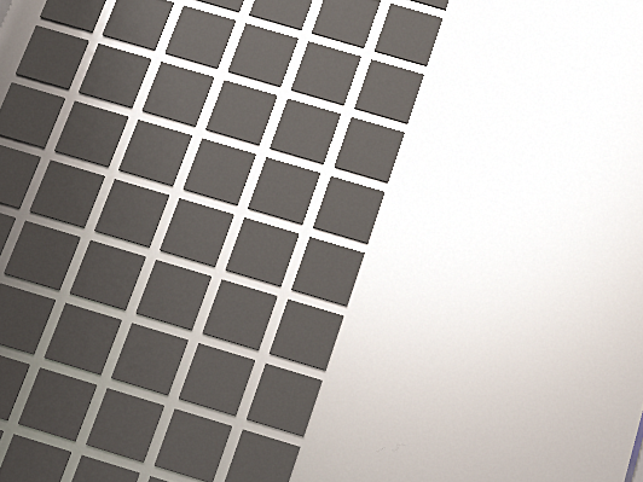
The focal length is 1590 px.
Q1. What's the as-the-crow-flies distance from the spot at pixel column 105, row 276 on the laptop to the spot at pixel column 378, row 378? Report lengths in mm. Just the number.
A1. 80

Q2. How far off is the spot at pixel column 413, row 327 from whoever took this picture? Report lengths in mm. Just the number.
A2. 432

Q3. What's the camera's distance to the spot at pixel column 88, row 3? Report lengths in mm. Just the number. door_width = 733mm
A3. 467

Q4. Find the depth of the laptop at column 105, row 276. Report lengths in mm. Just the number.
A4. 439

